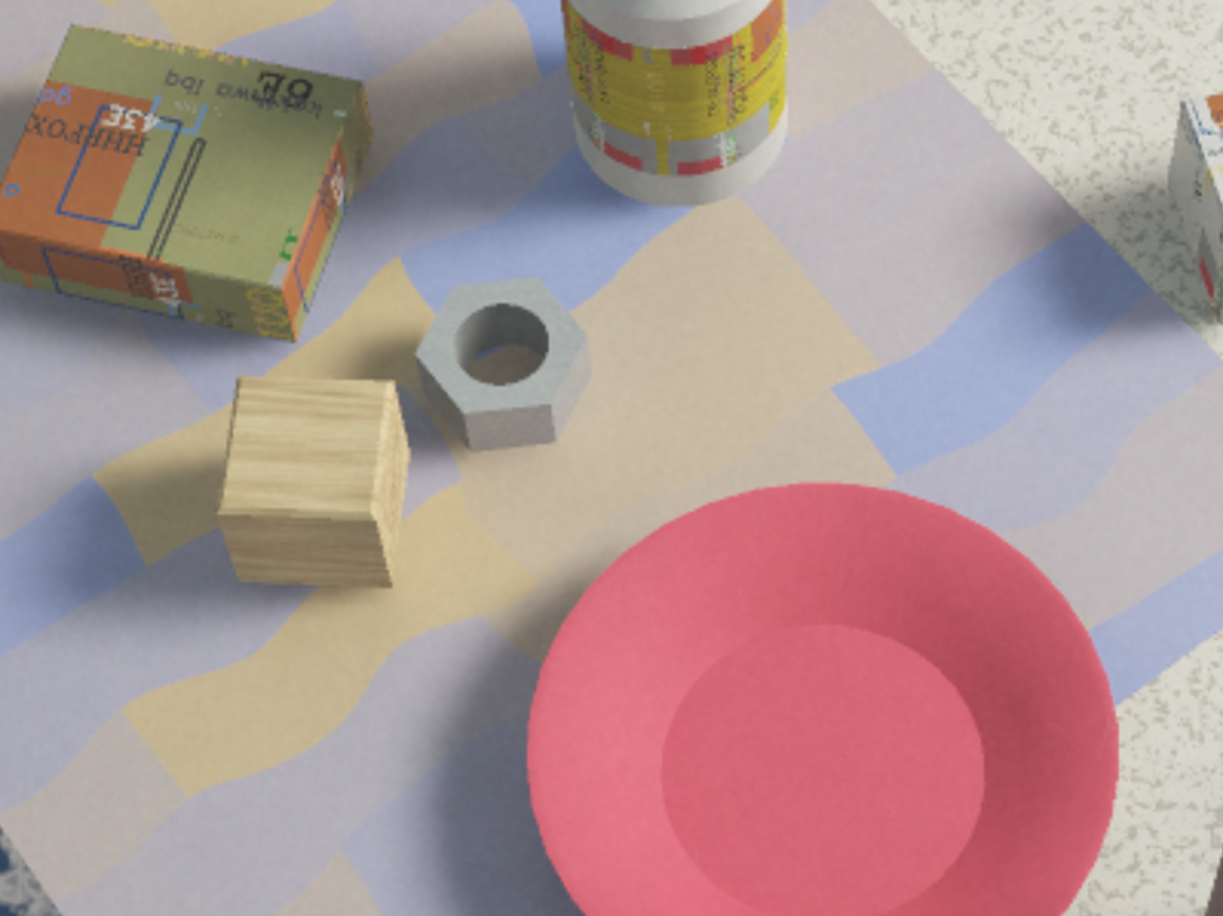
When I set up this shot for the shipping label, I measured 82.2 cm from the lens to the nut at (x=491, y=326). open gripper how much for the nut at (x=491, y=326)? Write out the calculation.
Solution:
Depth ≈ 82.2 cm (given)
Edges: (420, 373), (588, 355)
Span in pixels = √((588 - 420)² + (373 - 355)²) = 169 px
Focal length ≈ 3230 px
True span = depth · span in pixels / focal length = 82.2 · 169 / 3230 = 4.3 cm
